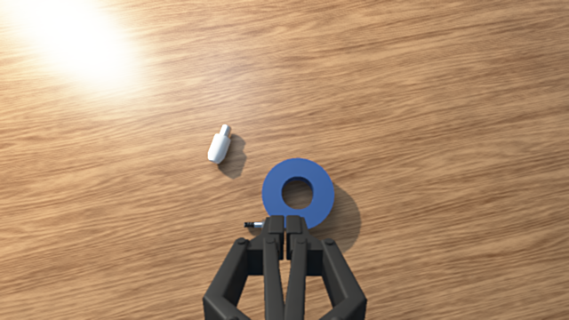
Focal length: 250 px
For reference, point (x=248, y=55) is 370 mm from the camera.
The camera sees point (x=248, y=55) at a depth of 370 mm.
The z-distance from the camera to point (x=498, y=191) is 312 mm.
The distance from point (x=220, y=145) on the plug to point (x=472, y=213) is 314 mm.
